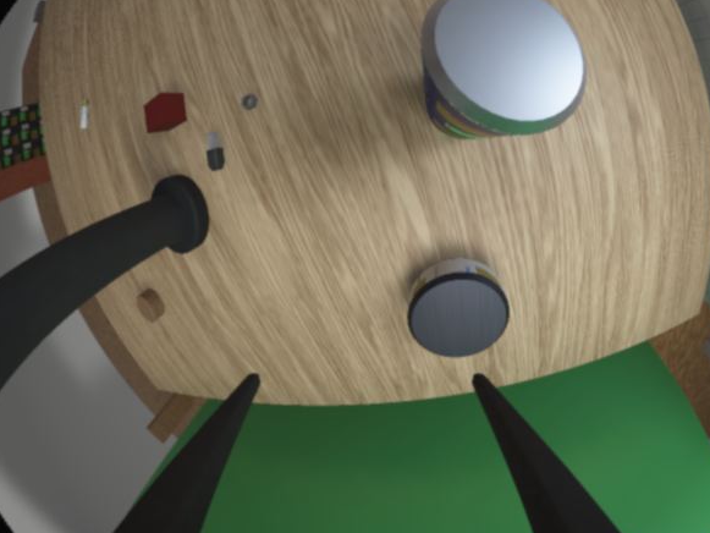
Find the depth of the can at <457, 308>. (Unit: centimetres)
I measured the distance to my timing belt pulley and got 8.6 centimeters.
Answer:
approximately 19.8 centimeters
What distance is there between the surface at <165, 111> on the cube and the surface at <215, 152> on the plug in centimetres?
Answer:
approximately 7.5 centimeters
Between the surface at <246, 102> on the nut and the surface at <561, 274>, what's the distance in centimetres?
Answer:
approximately 31.8 centimeters
